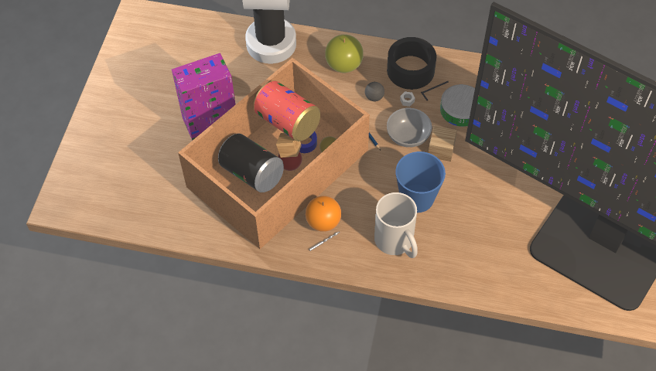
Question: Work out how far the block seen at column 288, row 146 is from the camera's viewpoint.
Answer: about 1.89 metres

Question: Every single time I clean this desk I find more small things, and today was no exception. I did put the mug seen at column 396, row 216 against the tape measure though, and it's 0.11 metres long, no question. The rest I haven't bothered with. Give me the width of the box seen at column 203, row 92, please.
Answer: about 0.1 metres

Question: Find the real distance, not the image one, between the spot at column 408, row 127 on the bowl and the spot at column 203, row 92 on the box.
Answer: about 0.39 metres

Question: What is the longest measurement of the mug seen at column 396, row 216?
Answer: 0.11 metres

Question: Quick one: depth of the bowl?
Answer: about 1.89 metres

